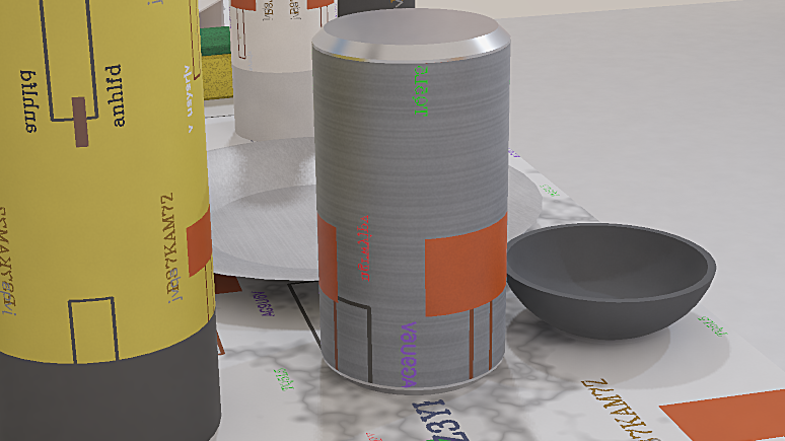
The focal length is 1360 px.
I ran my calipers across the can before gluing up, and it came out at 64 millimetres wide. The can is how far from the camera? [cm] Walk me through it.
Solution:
Real size = 6.4 cm (as stated)
Endpoints: (316, 201), (507, 201)
Apparent size = 507 - 316 = 191 px
Distance from the camera = focal length * real size / apparent size = 1360 * 6.4 / 191 = 45.6 cm
